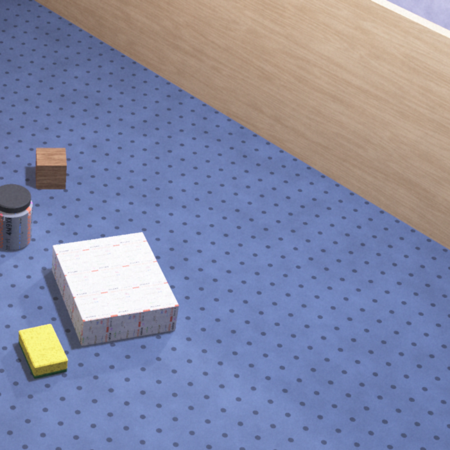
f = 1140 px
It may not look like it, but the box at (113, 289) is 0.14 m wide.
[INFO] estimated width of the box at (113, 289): 0.14 m
